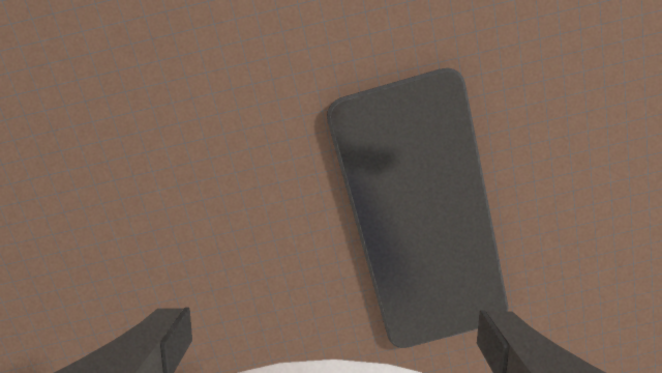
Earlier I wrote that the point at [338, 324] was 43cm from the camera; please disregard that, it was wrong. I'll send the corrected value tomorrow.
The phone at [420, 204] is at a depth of 21cm.
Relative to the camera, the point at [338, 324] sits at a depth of 24cm.
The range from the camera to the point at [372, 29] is 20cm.
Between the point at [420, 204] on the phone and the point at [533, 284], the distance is 9cm.
